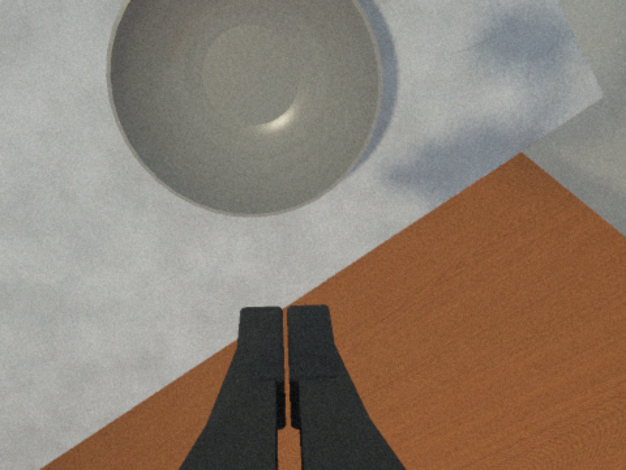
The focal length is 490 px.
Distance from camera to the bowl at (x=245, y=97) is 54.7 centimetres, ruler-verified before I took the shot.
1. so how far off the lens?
54.7 centimetres
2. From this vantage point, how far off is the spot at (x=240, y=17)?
50.6 centimetres
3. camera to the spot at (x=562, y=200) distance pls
114.7 centimetres
